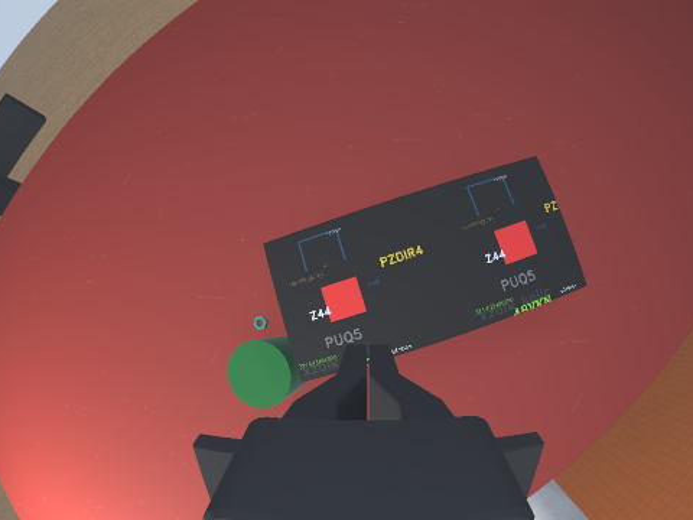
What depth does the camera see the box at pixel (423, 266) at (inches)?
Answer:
8
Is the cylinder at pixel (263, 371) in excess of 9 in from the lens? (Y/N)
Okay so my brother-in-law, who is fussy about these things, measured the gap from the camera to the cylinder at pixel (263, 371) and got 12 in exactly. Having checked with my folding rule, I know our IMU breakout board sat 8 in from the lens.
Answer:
Y
